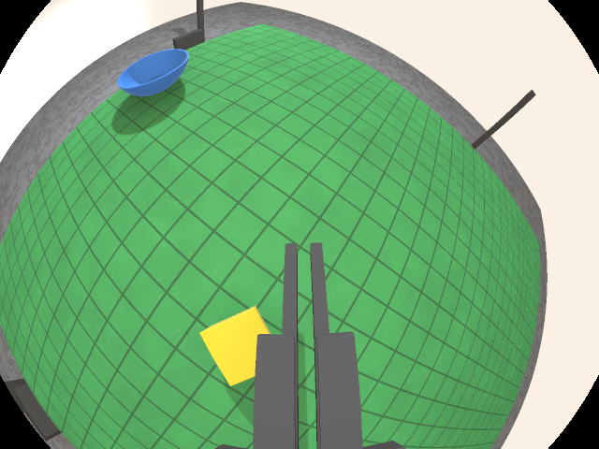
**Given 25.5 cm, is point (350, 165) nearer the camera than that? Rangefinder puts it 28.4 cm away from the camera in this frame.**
no

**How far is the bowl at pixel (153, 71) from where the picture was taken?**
roughly 27.2 cm

